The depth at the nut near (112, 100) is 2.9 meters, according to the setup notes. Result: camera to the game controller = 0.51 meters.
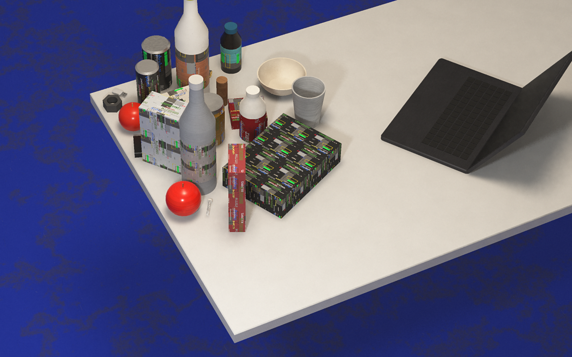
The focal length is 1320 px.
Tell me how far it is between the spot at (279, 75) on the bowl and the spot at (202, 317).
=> 0.75 meters
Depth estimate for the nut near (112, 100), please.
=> 2.9 meters
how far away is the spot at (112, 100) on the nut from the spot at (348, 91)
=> 0.52 meters
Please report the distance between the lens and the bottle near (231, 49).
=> 2.93 meters
